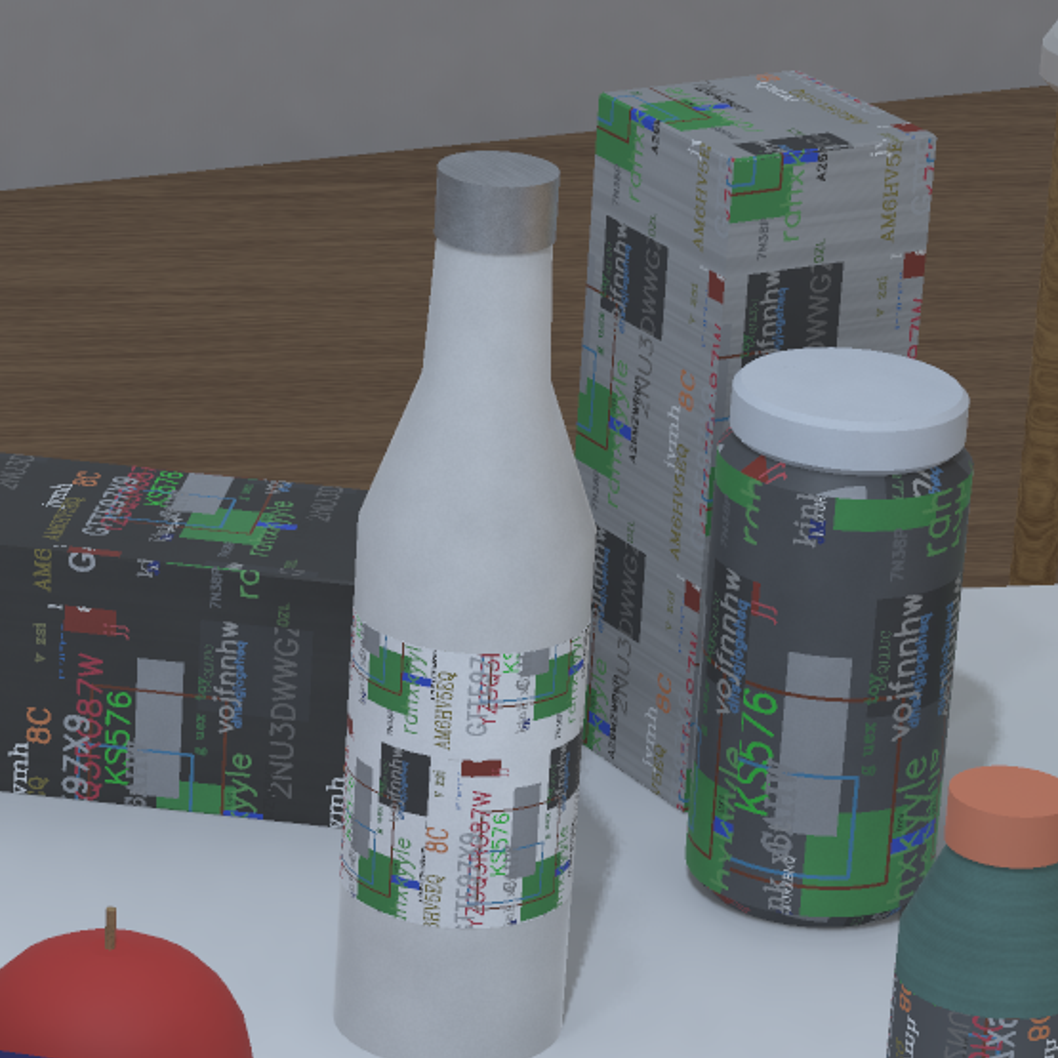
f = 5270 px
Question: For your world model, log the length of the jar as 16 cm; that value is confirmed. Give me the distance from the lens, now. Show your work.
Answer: Real size = 16.0 cm, as given
Edge pixels: (799, 926), (855, 349)
Apparent size = √((855 − 799)² + (926 − 349)²) = 580 px
Depth = focal length × real size / apparent size = 5270 × 16.0 / 580 = 145.4 cm
